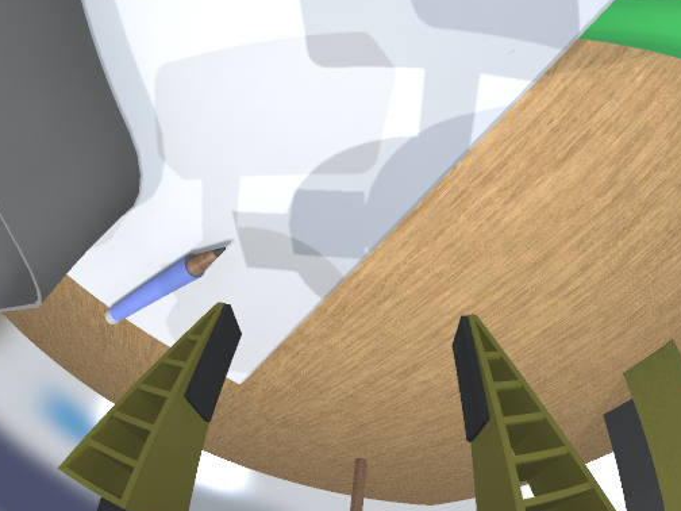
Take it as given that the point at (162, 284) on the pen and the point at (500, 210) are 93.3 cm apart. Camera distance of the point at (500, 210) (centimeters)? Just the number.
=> 87.5
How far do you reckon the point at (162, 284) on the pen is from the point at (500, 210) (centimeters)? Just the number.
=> 93.3
